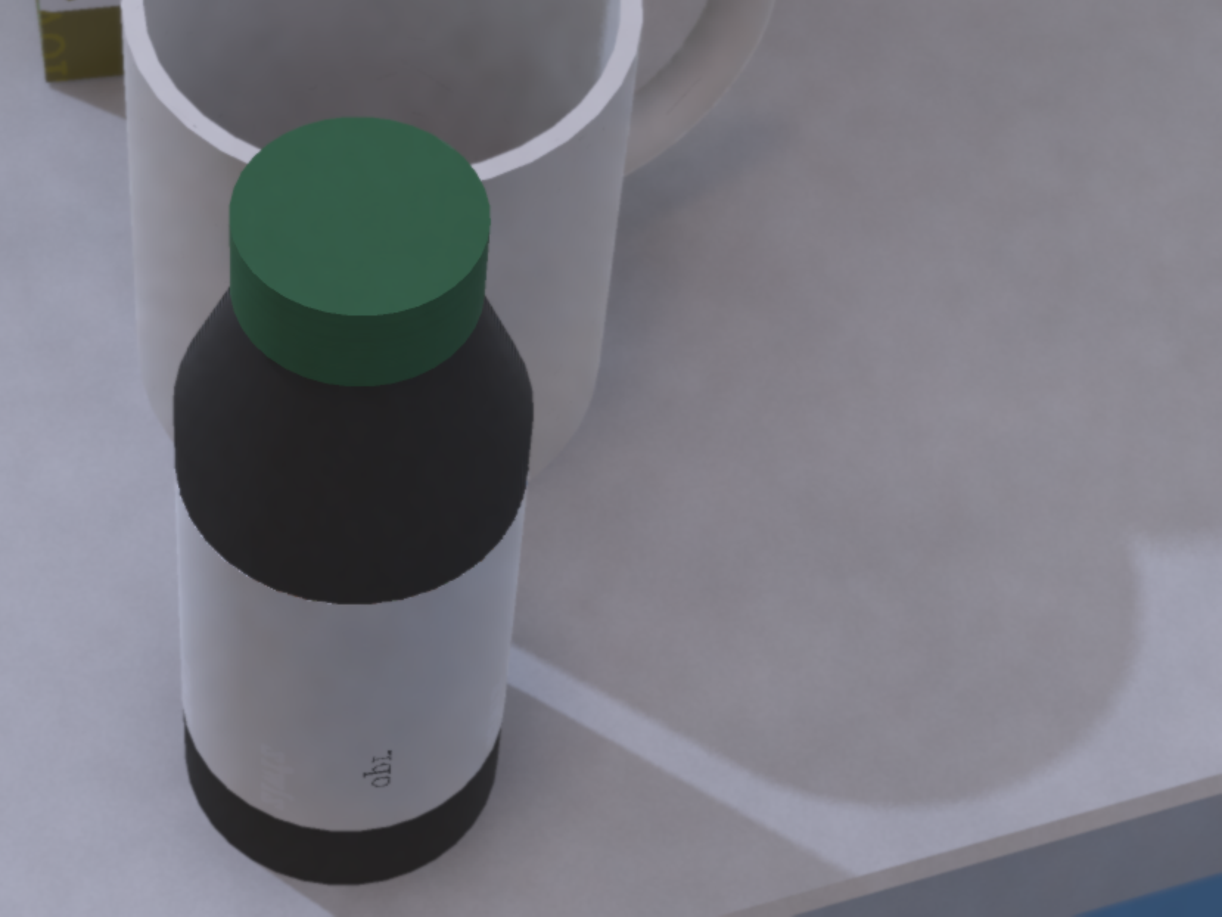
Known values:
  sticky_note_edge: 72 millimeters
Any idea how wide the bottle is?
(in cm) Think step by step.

Depth ≈ 41.0 cm
Edge pixels: (176, 500), (525, 500)
Span in pixels = 525 - 176 = 349 px
Focal length ≈ 3340 px
Physical span = depth · span in pixels / focal length = 41.0 · 349 / 3340 = 4.3 cm
